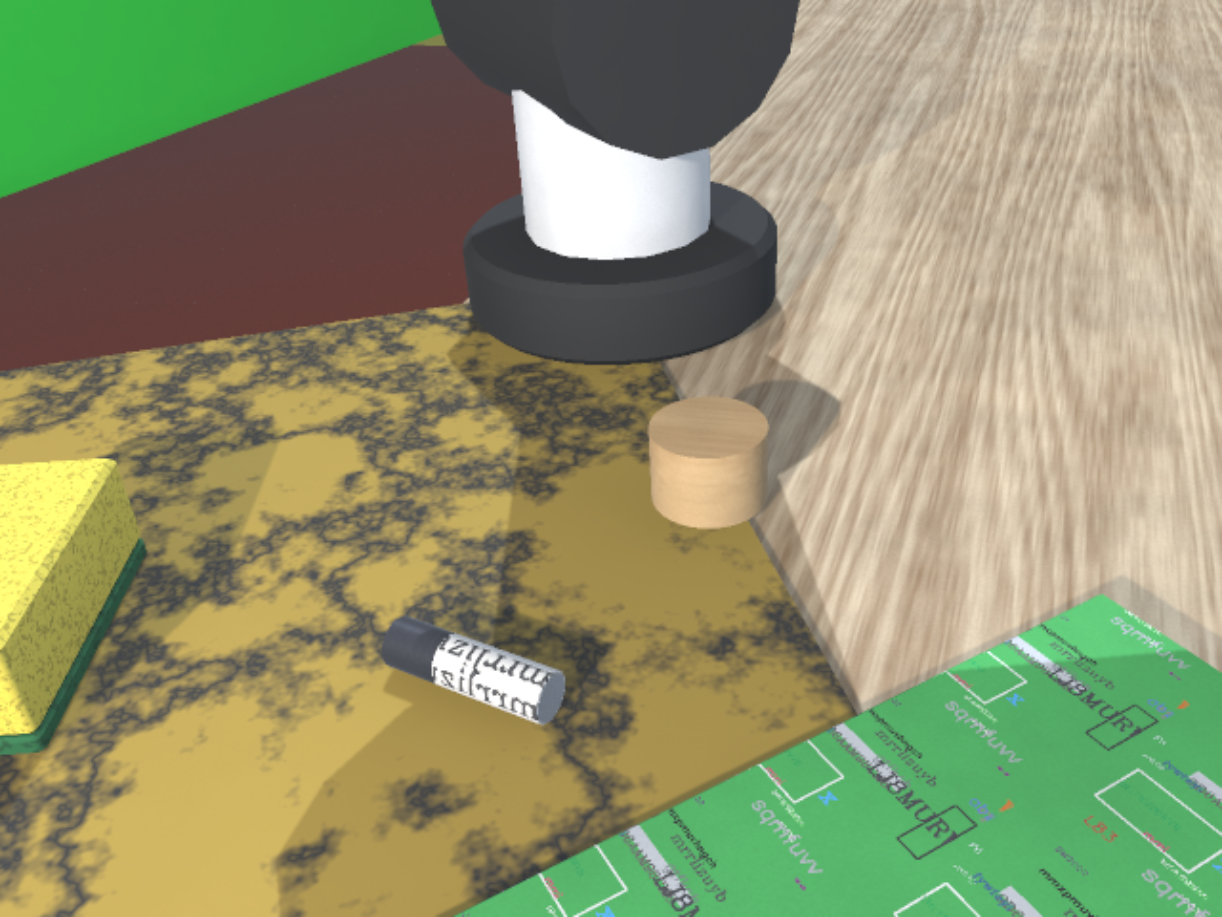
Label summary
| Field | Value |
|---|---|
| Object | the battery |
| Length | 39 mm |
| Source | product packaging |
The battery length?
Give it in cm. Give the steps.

Actual span ≈ 3.9 cm (your figure)
No estimate is needed, so the answer is 3.9 cm.
